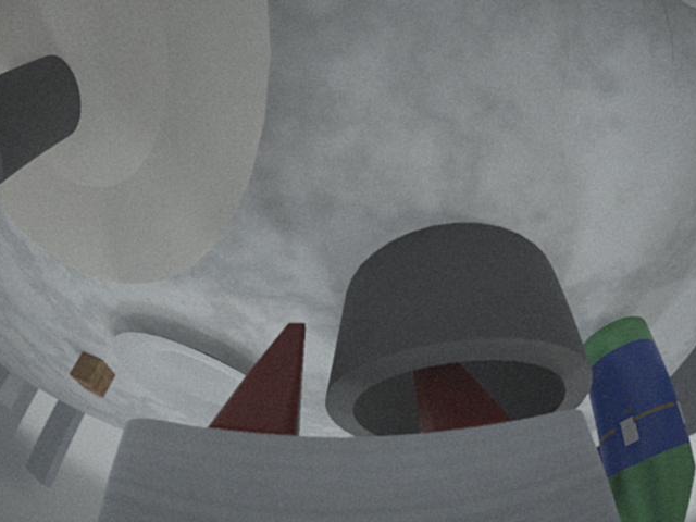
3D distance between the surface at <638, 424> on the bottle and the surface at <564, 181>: 4.3 in
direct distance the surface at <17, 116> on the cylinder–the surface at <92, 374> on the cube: 11.1 in
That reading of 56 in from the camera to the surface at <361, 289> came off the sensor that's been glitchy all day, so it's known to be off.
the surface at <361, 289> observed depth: 4.4 in
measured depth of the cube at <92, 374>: 9.4 in
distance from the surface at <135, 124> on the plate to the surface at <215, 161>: 1.7 in
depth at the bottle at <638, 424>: 3.5 in
